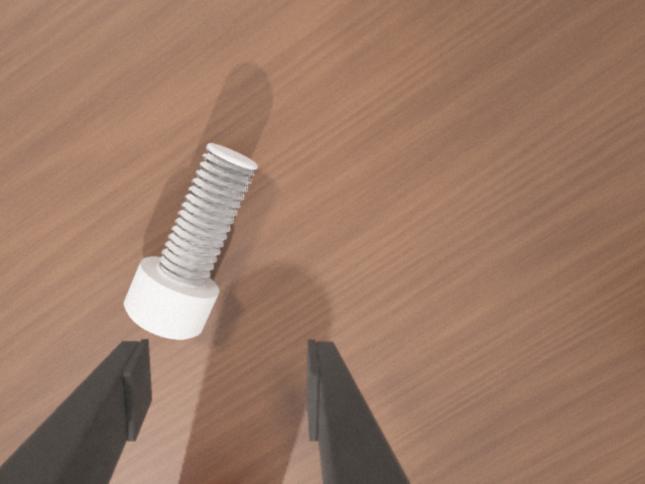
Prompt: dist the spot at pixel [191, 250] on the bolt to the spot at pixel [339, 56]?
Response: roughly 0.071 meters

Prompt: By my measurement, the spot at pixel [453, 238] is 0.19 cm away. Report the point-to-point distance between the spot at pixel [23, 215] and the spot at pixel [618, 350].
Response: roughly 0.2 meters

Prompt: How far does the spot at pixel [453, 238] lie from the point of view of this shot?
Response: That 0.19 cm doesn't fit this picture. I'd estimate 0.186 meters.

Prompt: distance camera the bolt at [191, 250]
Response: roughly 0.16 meters

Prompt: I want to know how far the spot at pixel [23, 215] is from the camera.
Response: roughly 0.173 meters

